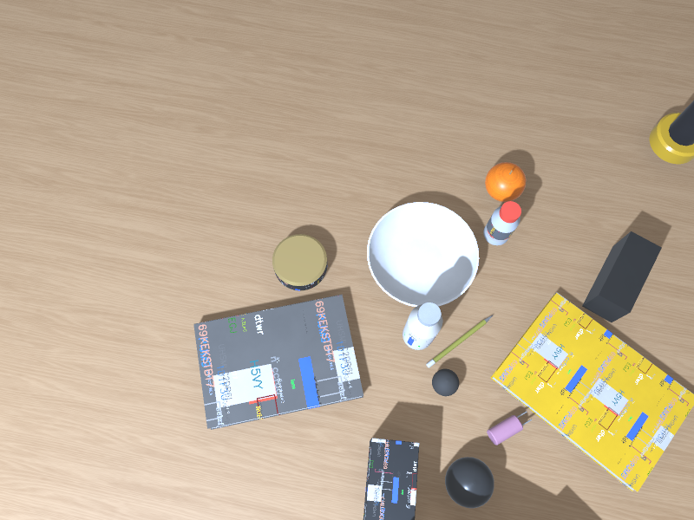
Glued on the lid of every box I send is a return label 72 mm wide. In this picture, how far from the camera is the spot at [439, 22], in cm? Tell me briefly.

Close to 113.6 centimetres.

